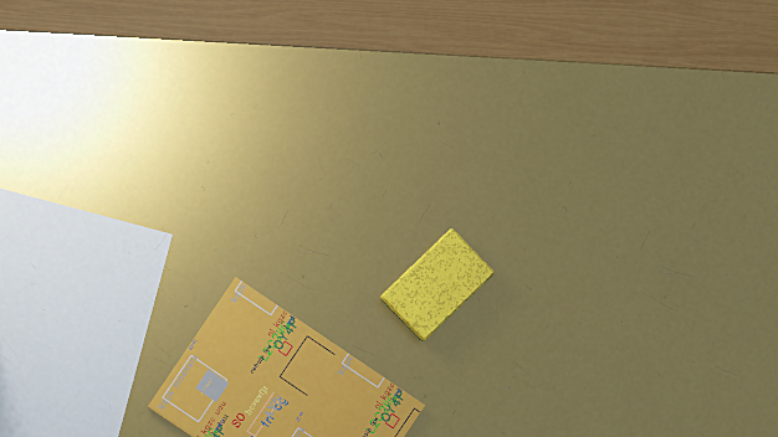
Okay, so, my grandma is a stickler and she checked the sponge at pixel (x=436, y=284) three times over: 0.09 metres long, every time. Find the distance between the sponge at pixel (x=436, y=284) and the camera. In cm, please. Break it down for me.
Actual span ~ 9.0 cm (your figure)
Edge pixels: (401, 319), (473, 250)
Apparent span = sqrt((473 - 401)**2 + (319 - 250)**2) = 100 px
Focal length ~ 2060 px
Distance from the camera = focal length * actual span / apparent span = 2060 * 9.0 / 100 = 185.4 cm
